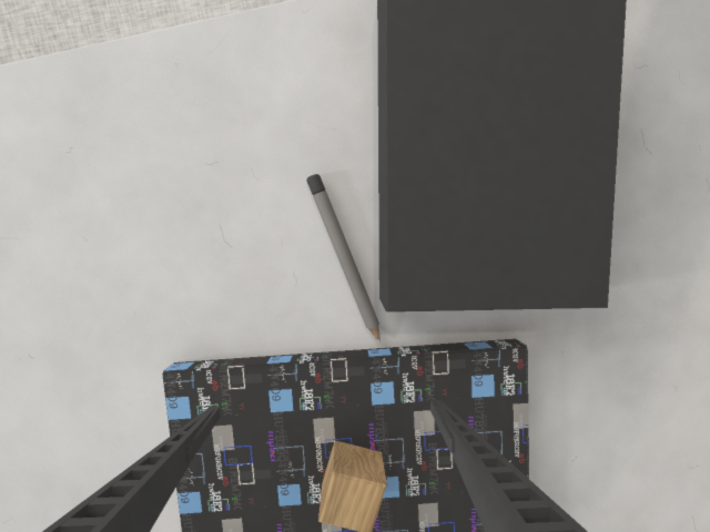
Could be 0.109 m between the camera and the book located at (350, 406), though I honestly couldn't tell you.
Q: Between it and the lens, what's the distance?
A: The book located at (350, 406) sits about 0.183 m away.
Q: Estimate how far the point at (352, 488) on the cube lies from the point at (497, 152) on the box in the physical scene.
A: Roughly 0.17 m.
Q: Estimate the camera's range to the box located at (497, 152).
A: Somewhere near 0.15 m.
